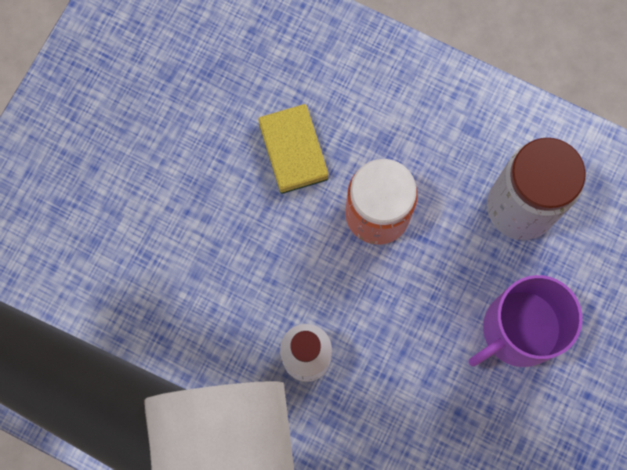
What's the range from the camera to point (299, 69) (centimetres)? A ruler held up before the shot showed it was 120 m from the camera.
It looks closer to 121.8 centimetres, so I'd double-check that 120 m.

